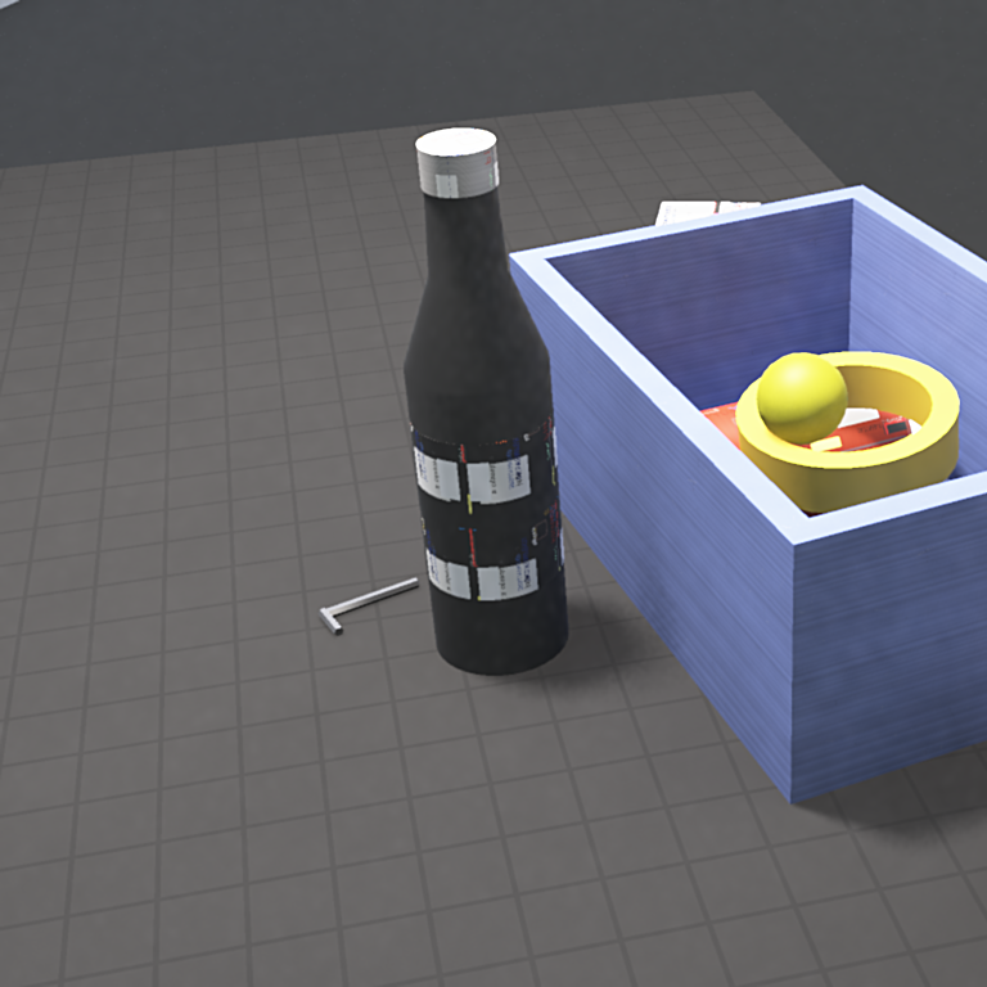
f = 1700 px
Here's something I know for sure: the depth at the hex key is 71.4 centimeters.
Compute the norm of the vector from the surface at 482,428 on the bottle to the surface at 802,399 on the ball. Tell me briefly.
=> I get 12.5 centimeters.
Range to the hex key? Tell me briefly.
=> From what you told me, 71.4 centimeters.
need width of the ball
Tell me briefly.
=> 3.5 centimeters
